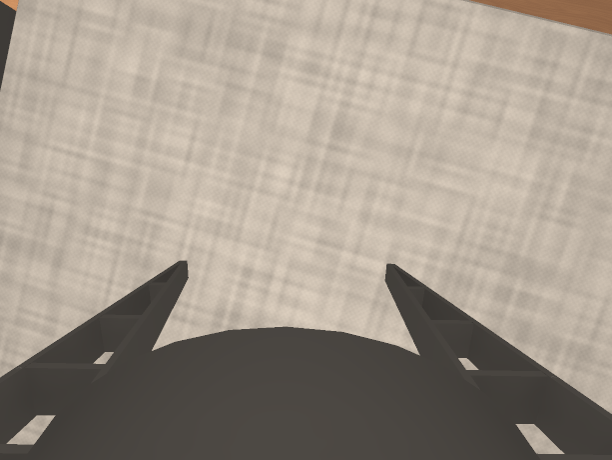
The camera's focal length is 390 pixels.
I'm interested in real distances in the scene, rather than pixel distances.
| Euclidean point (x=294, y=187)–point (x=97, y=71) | 125 mm |
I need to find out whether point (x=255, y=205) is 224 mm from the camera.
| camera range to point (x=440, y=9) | 201 mm |
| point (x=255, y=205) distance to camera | 211 mm |
